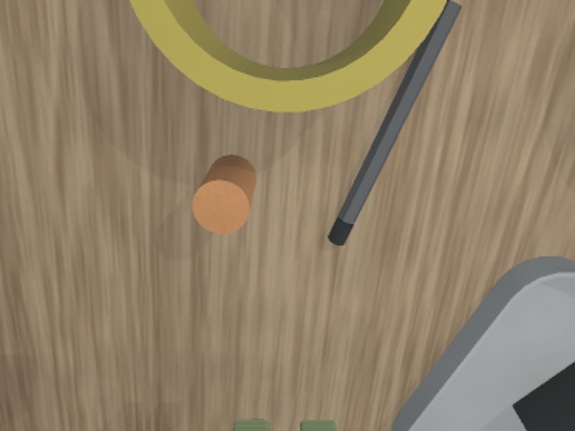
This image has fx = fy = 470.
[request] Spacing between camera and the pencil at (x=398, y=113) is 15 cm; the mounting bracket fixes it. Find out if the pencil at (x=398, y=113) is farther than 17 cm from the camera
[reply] nope
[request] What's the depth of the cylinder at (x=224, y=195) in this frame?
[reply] around 14 cm
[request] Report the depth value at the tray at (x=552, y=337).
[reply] around 19 cm
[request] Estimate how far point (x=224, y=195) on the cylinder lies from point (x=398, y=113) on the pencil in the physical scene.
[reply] around 6 cm
